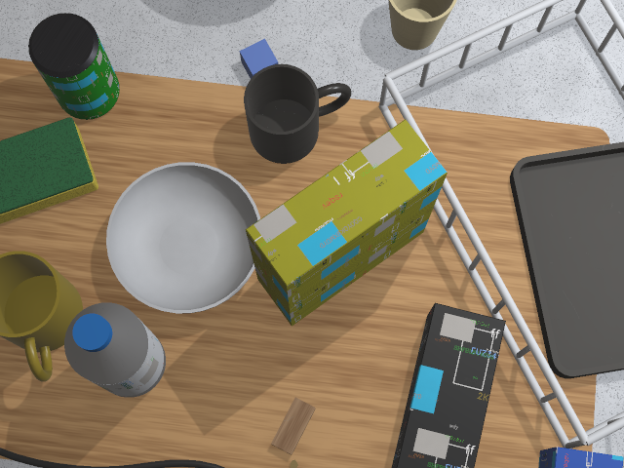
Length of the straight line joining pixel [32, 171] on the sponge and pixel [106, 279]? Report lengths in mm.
130

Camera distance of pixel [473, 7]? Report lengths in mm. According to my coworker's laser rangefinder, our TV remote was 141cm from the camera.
1157

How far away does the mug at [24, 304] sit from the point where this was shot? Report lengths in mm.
1075

